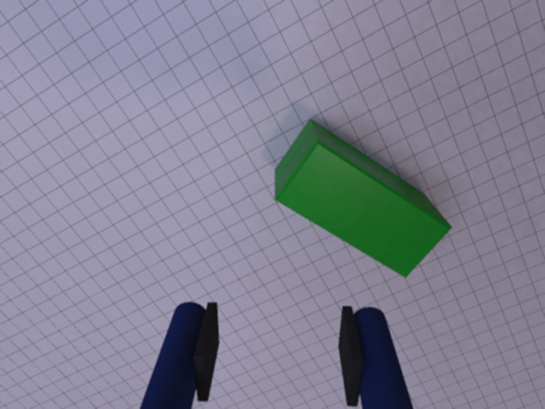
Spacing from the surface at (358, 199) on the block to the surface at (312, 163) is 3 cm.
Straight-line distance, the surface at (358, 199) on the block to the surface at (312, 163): 3 cm.
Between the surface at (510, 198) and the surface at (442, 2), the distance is 12.4 cm.
